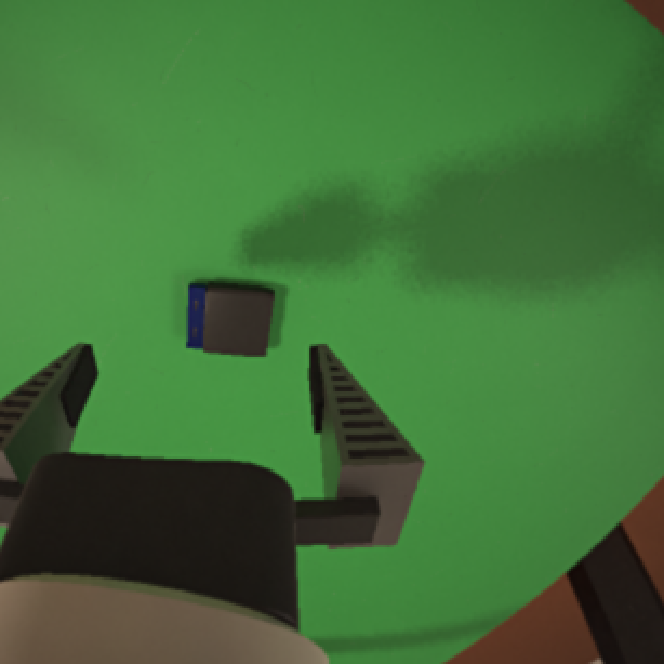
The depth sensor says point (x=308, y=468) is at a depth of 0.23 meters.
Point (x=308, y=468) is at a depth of 0.23 meters.
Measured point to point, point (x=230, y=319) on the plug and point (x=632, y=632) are 1.11 meters apart.
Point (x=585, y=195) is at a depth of 0.17 meters.
